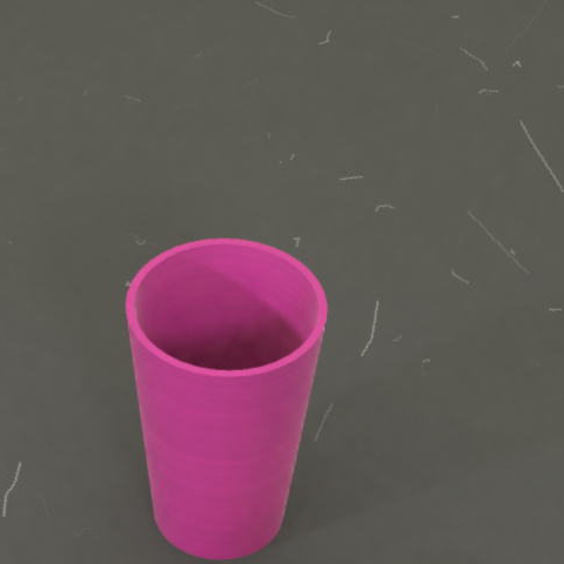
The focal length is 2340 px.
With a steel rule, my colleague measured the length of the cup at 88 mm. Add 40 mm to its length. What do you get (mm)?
128 mm.

